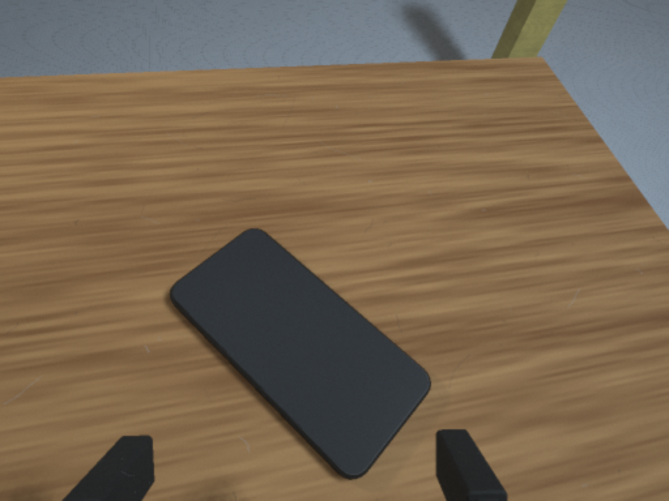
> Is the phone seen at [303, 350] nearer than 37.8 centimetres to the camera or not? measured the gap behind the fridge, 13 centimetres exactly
Yes
